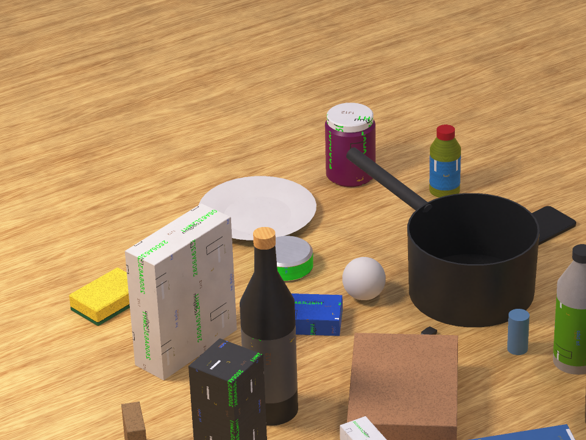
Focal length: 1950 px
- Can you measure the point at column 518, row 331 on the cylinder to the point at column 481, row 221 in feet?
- 0.9 feet
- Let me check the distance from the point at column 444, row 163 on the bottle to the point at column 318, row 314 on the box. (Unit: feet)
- 1.4 feet
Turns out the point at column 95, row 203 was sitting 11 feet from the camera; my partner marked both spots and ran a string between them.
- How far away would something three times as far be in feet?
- 33 feet
